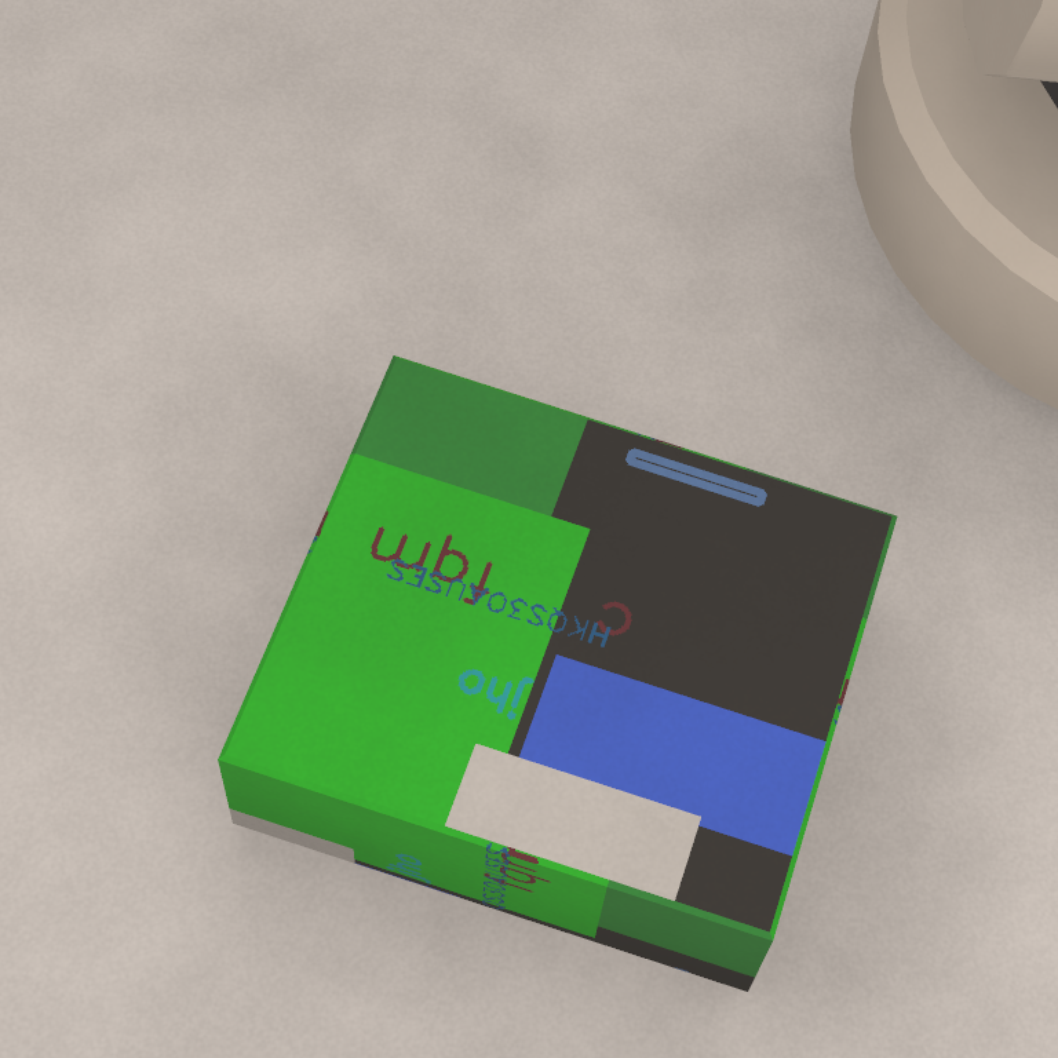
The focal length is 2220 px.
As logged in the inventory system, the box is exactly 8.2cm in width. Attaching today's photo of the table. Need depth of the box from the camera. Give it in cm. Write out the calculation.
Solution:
Physical size = 8.2 cm (your figure)
Opposite edges: (295, 581), (827, 755)
Apparent size = √((827 − 295)² + (755 − 581)²) = 560 px
Distance = focal length × physical size ÷ apparent size = 2220 × 8.2 ÷ 560 = 32.5 cm
